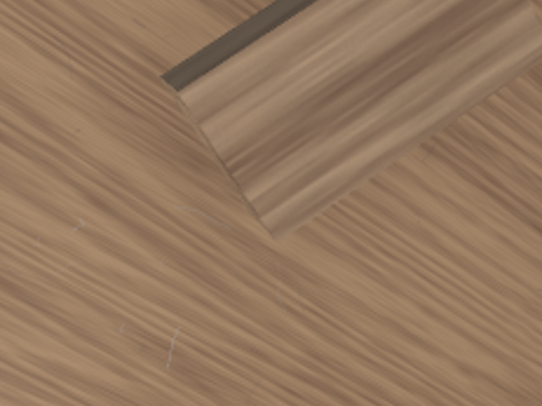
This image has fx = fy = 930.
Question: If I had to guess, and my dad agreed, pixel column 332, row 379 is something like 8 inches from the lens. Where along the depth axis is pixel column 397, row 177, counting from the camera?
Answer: approximately 10.7 inches

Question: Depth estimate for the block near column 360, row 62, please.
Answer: approximately 9 inches

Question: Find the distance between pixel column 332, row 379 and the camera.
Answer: approximately 11.1 inches

